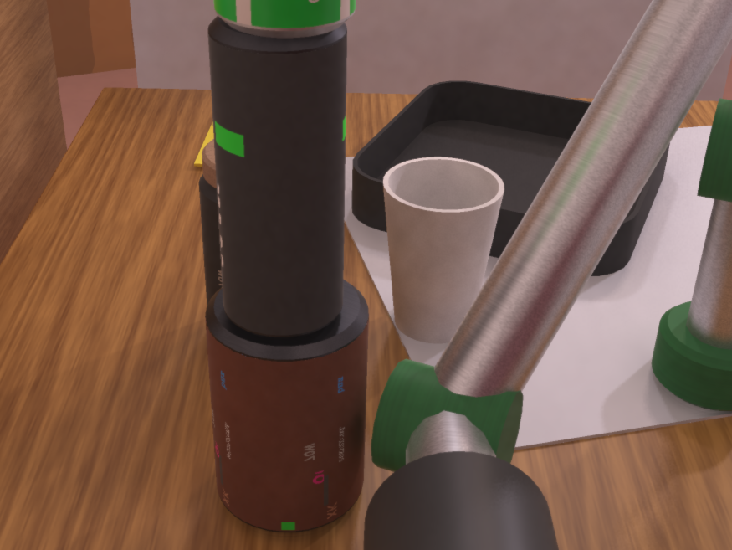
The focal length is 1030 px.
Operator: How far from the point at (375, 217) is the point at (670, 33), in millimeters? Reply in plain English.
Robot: About 318mm apart.
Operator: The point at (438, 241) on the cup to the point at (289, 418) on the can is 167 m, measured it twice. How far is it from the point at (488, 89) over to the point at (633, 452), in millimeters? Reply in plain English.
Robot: Somewhere around 422mm.
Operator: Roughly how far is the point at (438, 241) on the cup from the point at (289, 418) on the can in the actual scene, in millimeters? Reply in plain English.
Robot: It looks closer to 167mm, so I'd double-check that 167 m.
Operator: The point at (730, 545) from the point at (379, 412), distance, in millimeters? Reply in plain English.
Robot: The distance is about 185mm.
